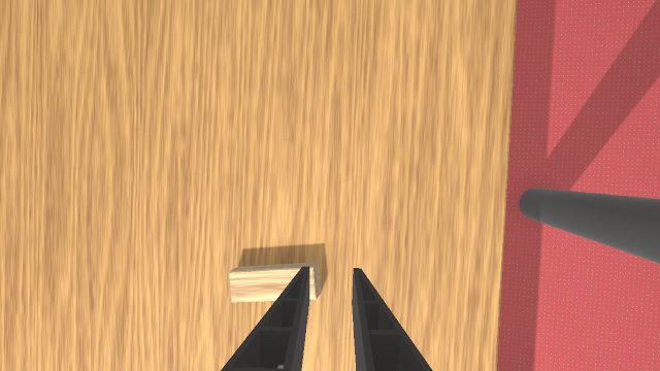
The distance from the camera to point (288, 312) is 5 inches.
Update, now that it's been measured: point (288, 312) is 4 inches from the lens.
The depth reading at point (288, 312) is 4 inches.
